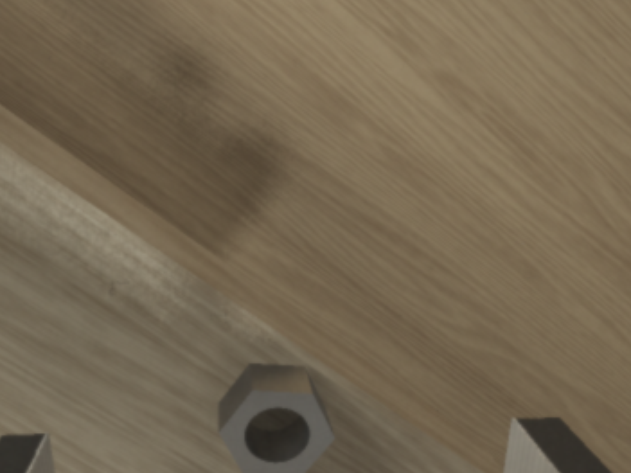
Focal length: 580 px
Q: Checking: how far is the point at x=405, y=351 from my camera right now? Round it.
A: around 107 cm
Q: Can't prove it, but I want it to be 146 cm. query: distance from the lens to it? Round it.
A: around 107 cm
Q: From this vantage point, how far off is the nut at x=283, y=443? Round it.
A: around 16 cm
